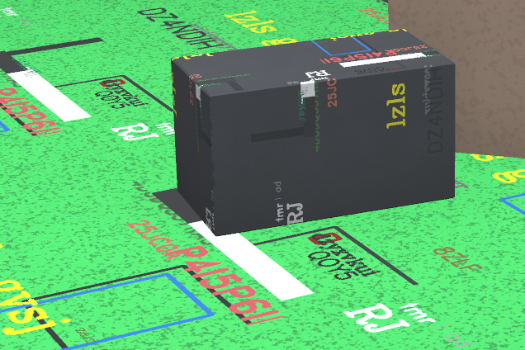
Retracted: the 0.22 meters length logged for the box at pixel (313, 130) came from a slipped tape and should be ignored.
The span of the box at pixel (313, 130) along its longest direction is 0.14 meters.
